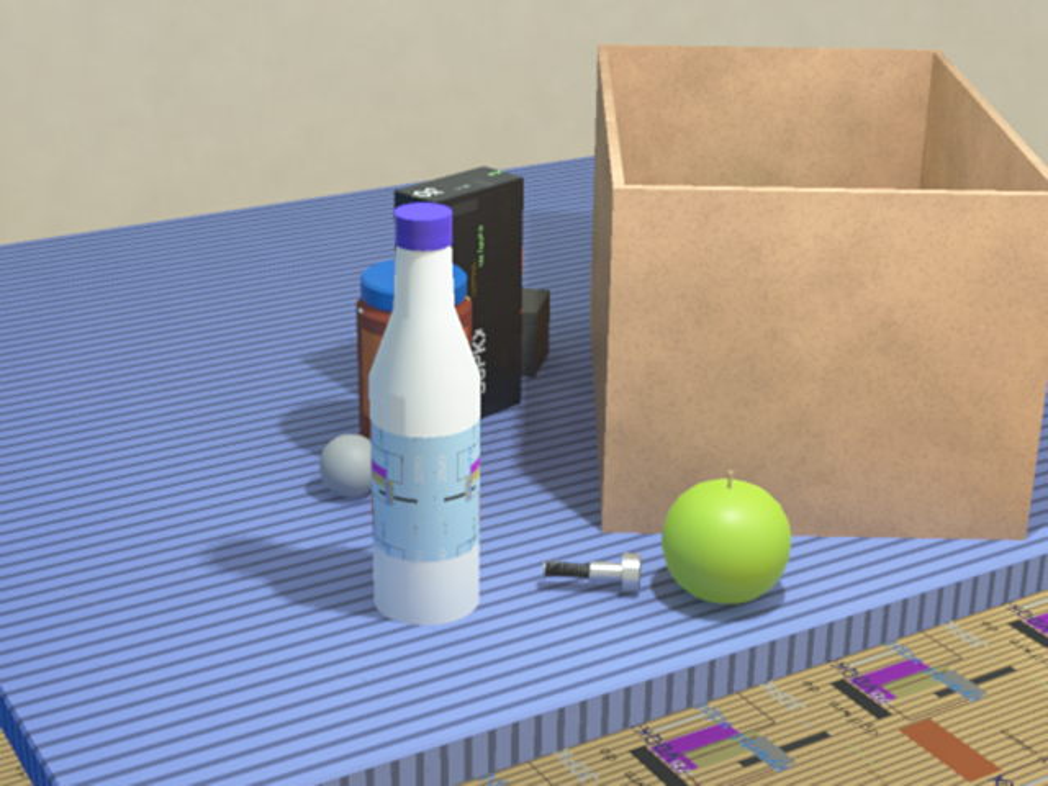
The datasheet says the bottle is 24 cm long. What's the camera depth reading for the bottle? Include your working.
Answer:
Actual span = 24.0 cm, as given
Endpoints: (424, 203), (424, 624)
Span in pixels = 624 - 203 = 421 px
Focal length ≈ 1810 px
Distance from the camera = focal length × actual span / span in pixels = 1810 × 24.0 / 421 = 103.2 cm
